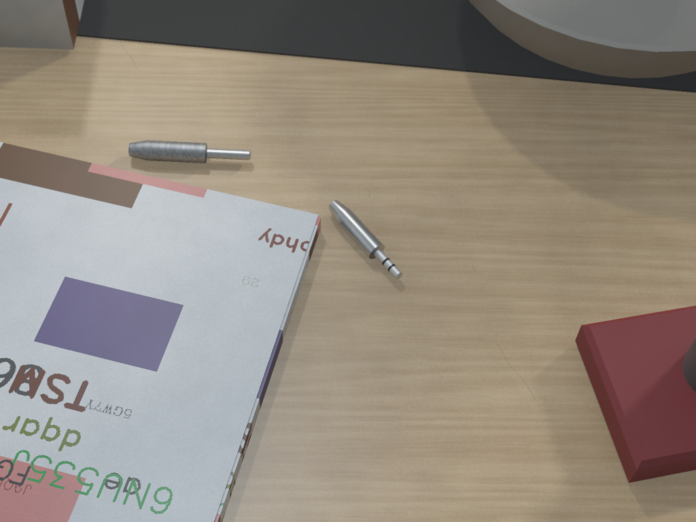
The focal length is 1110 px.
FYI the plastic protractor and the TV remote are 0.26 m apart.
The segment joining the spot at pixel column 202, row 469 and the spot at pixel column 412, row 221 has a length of 0.132 m.
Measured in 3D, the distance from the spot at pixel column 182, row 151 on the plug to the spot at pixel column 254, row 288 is 0.073 m.
